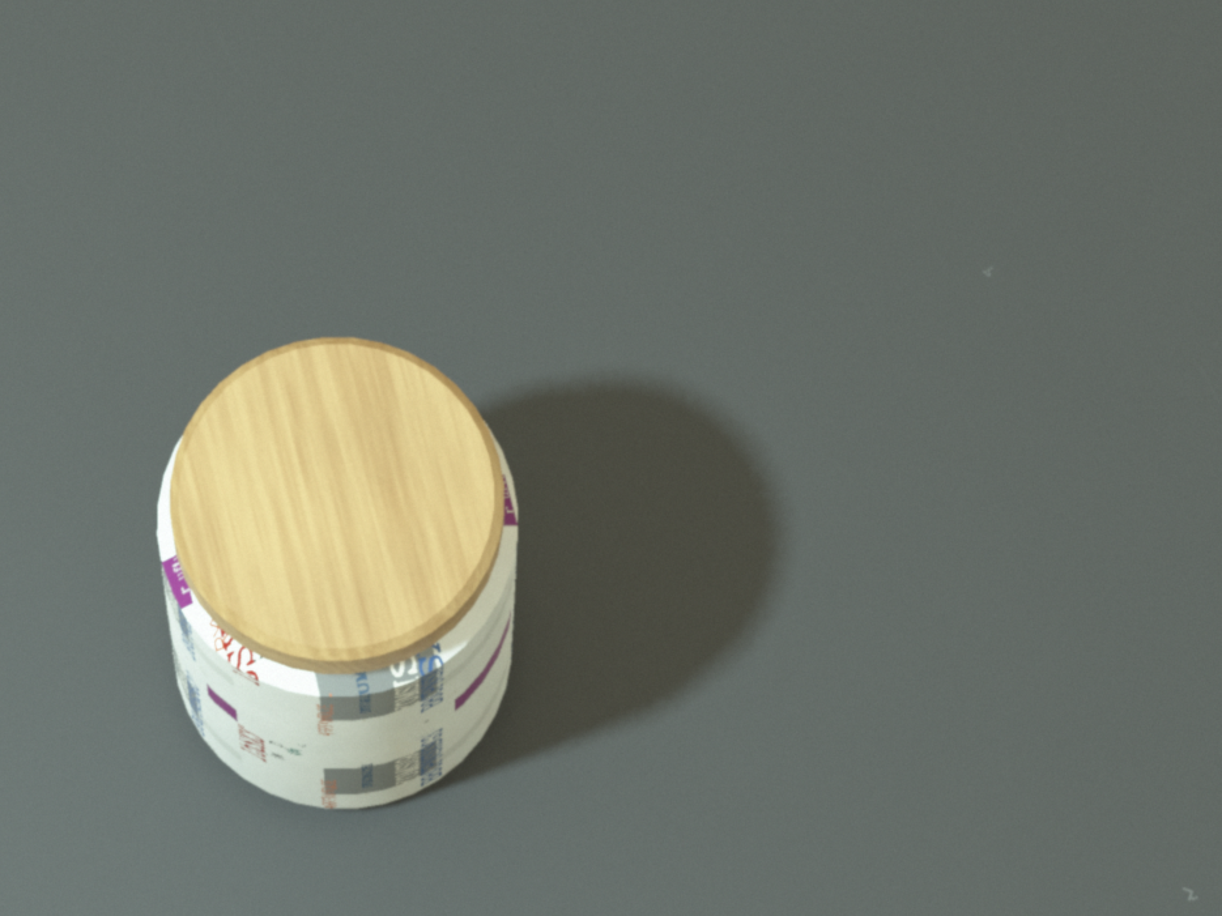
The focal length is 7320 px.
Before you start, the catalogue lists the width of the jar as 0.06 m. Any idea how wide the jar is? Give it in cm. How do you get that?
Physical span ~ 6.0 cm (as stated)
So the width is 6.0 cm.
